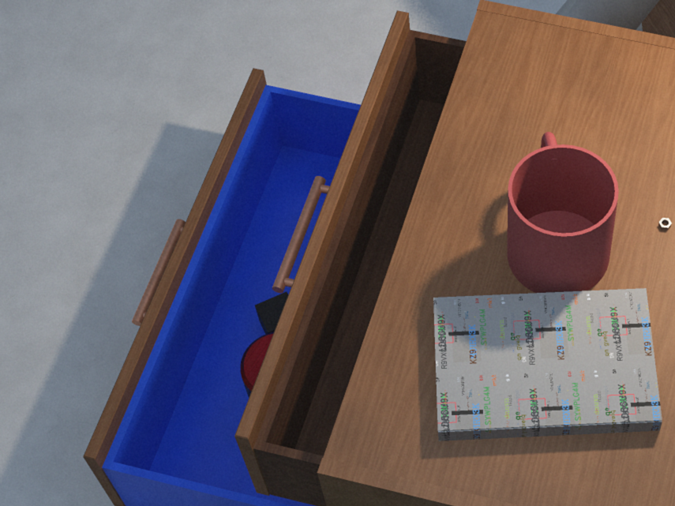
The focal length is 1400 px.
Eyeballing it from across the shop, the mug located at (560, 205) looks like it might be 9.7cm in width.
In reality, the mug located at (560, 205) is 8.6cm wide.
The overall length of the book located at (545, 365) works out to 17.9cm.
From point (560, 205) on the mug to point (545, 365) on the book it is 16.1cm.
